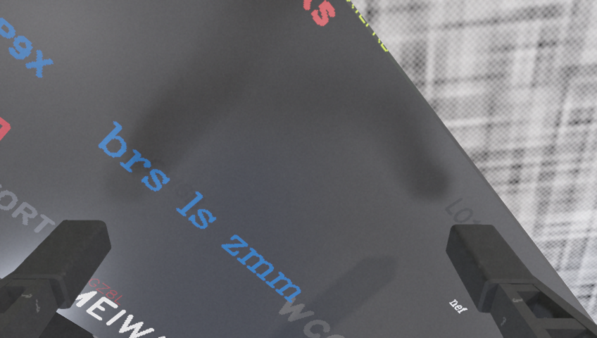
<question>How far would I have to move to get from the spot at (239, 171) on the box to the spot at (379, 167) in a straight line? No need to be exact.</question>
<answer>3 centimetres</answer>
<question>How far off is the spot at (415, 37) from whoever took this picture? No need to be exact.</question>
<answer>12 centimetres</answer>
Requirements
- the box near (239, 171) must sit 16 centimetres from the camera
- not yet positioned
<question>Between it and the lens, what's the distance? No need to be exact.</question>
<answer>9 centimetres</answer>
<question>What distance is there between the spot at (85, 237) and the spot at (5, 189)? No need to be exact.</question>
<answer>3 centimetres</answer>
